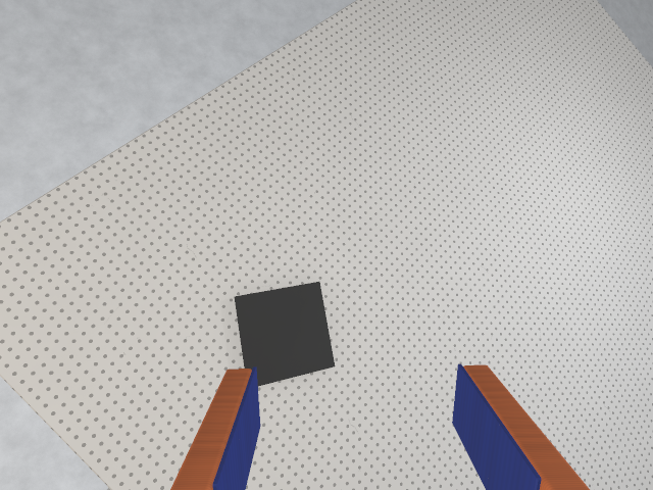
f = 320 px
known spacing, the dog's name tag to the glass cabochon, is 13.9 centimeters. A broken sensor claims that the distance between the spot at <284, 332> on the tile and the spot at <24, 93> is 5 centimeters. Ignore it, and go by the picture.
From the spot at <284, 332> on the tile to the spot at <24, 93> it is 125 centimeters.
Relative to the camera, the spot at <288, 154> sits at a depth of 39.5 centimeters.
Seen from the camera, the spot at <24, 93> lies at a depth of 101.1 centimeters.
